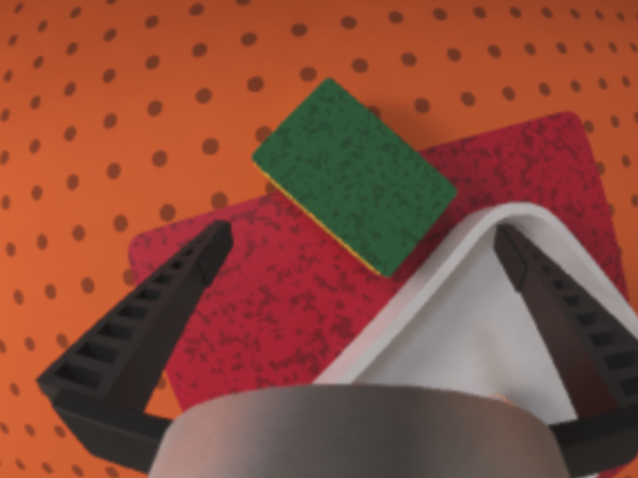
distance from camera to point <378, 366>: 260 mm.
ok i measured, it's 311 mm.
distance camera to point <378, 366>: 311 mm.
